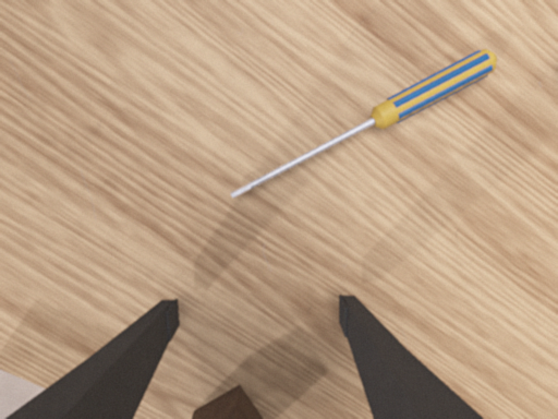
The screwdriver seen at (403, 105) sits 156 millimetres from the camera.
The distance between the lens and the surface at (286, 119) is 167 millimetres.
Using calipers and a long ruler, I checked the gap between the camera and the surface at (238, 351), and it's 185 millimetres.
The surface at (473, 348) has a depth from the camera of 188 millimetres.
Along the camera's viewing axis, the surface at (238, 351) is 185 millimetres out.
